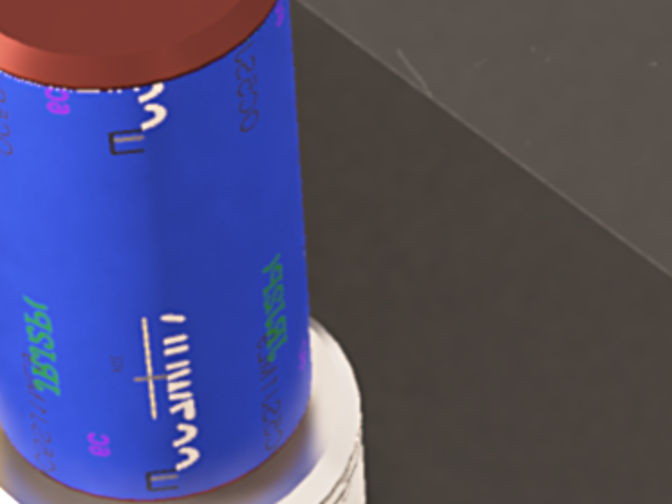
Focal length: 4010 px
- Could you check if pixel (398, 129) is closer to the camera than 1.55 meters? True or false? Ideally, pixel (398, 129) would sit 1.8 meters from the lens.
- true
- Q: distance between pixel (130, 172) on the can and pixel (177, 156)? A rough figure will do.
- 0.01 meters
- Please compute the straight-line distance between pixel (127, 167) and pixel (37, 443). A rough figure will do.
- 0.09 meters
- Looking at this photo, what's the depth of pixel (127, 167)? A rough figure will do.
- 0.74 meters
